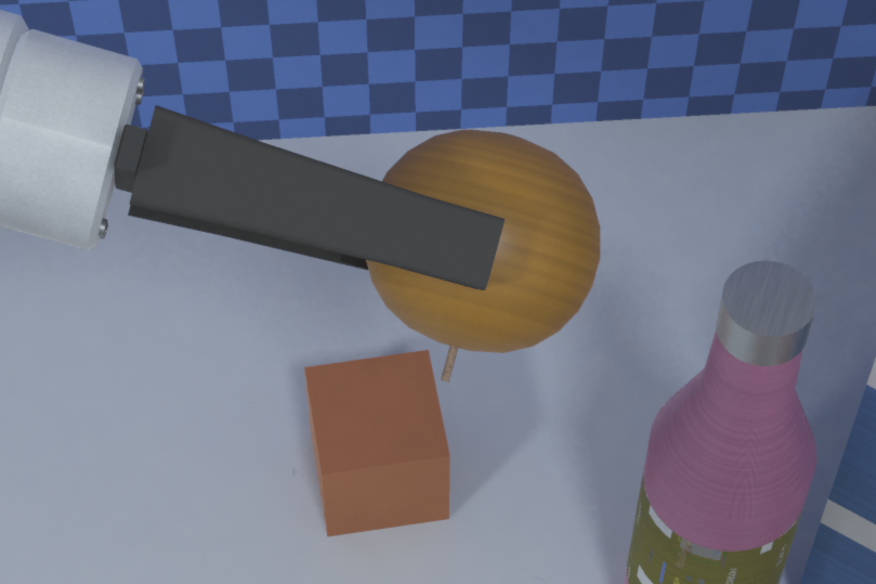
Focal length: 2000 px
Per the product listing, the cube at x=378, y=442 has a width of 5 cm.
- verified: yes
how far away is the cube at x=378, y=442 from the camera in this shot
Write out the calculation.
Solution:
Actual span = 5.0 cm (as stated)
Edge pixels: (314, 452), (444, 433)
Apparent span = sqrt((444 - 314)^2 + (452 - 433)^2) = 131 px
Depth = focal length * actual span / apparent span = 2000 * 5.0 / 131 = 76.3 cm
